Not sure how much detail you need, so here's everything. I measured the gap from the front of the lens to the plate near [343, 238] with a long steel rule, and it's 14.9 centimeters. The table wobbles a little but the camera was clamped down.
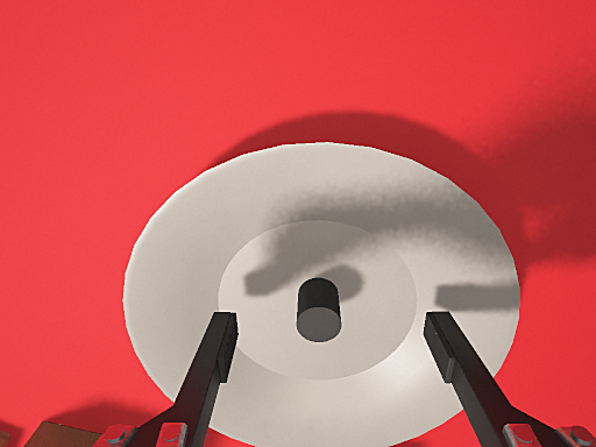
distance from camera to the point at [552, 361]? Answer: 17.9 centimeters.
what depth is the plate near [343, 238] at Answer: Depth: 14.9 centimeters.
